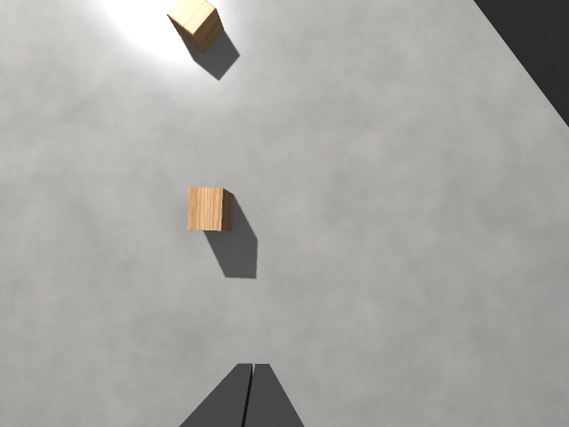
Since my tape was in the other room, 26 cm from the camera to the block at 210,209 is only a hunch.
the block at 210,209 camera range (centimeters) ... 30.4
